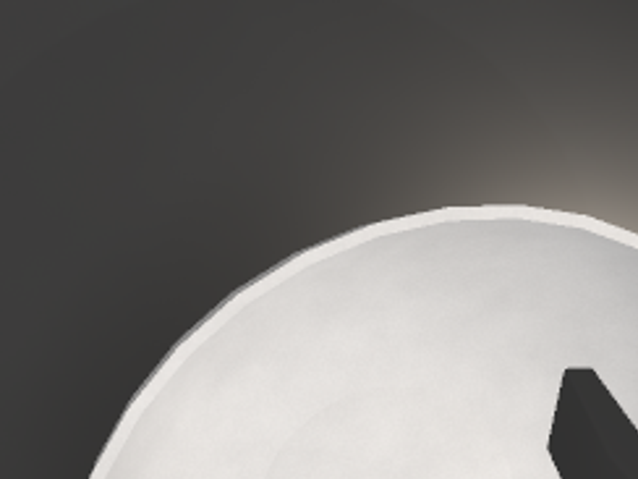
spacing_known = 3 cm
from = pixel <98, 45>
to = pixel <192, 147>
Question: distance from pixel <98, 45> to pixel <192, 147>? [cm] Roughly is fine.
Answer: 3

